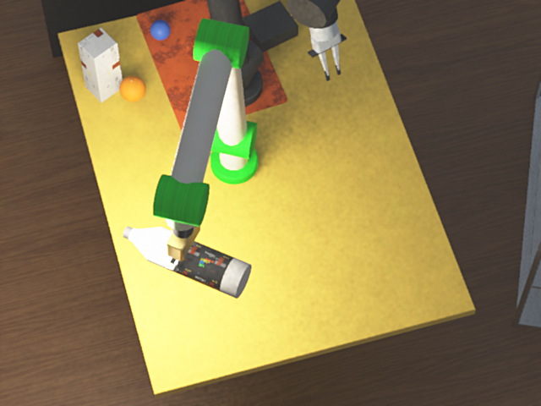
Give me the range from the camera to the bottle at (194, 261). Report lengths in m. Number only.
3.53

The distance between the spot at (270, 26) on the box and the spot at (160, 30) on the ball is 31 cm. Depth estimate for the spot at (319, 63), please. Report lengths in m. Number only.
4.27

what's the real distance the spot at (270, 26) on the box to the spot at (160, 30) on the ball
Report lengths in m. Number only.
0.31

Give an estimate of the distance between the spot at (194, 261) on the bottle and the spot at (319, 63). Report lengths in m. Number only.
0.95

